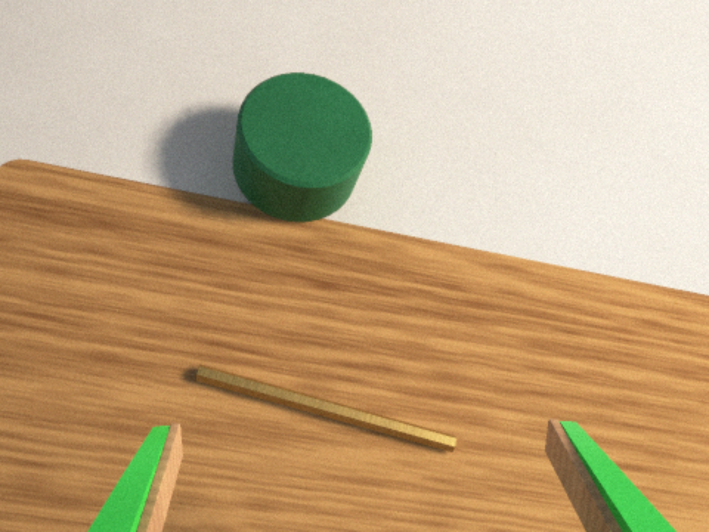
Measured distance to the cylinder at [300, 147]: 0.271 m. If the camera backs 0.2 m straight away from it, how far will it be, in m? 0.471
